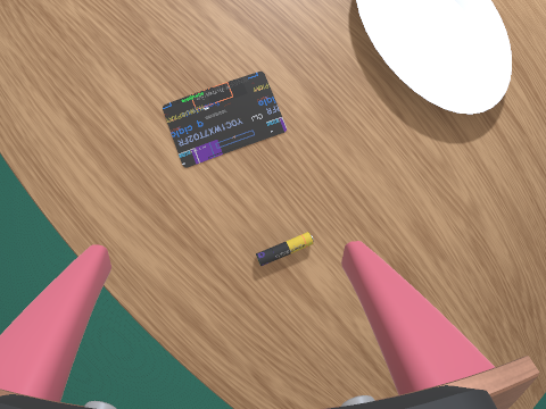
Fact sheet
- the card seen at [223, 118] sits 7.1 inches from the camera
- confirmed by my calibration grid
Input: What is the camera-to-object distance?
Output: 7.1 inches.
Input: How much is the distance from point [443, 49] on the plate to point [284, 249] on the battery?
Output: 6.9 inches.
